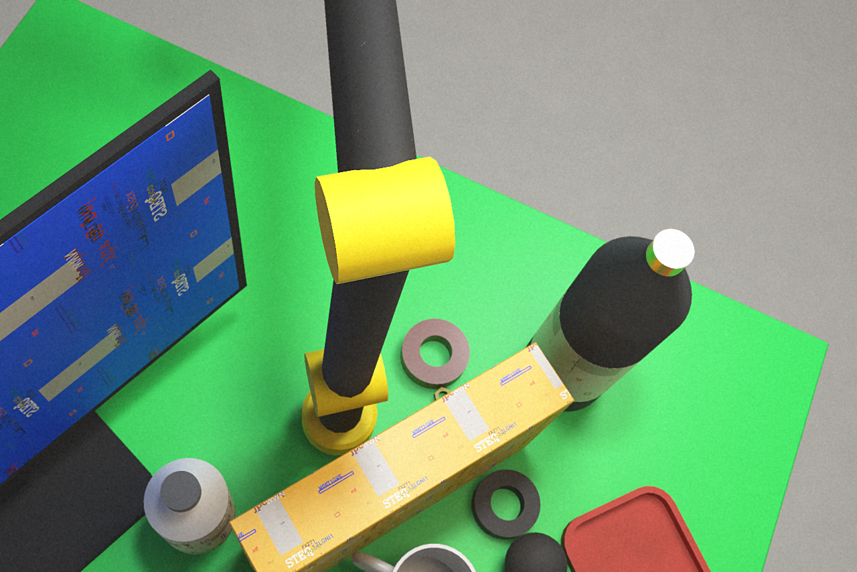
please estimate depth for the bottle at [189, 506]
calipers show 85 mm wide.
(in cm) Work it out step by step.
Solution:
True size = 8.5 cm (given)
Opposite edges: (161, 535), (221, 475)
Size in the image = √((221 − 161)² + (535 − 475)²) = 85 px
Focal length ≈ 980 px
Distance from the camera = focal length × true size / size in the image = 980 × 8.5 / 85 = 98.0 cm
